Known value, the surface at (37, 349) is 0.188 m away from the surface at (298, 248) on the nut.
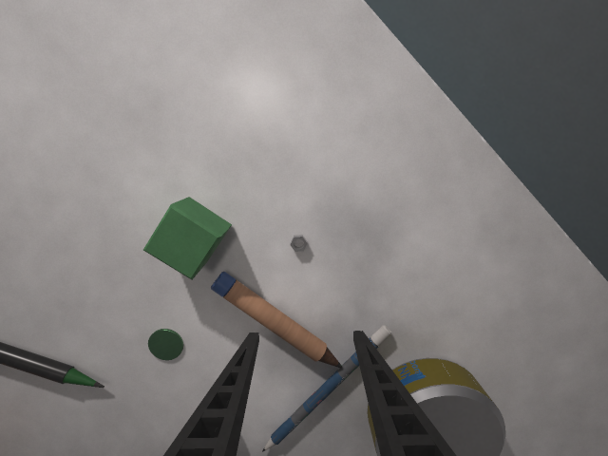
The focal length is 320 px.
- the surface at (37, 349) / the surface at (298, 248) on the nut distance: 0.188 m
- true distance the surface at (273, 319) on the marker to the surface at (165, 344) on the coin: 0.077 m
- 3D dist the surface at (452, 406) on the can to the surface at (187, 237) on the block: 0.179 m
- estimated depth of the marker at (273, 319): 0.194 m
